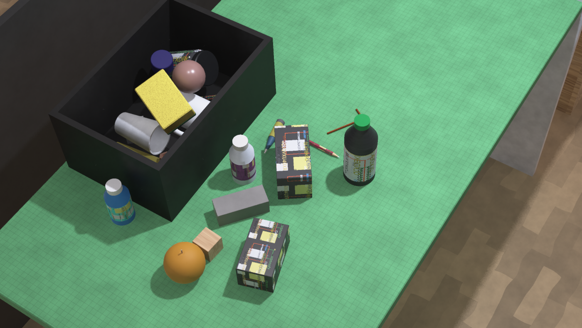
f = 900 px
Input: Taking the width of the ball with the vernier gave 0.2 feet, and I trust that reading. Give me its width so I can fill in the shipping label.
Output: 0.2 feet
